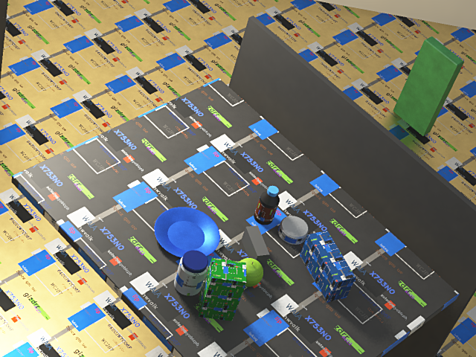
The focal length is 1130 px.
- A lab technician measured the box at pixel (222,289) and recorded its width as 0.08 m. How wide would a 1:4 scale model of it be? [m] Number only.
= 0.02
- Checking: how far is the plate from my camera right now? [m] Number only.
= 2.53
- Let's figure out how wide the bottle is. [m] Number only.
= 0.05
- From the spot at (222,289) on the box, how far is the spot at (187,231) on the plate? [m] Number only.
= 0.26
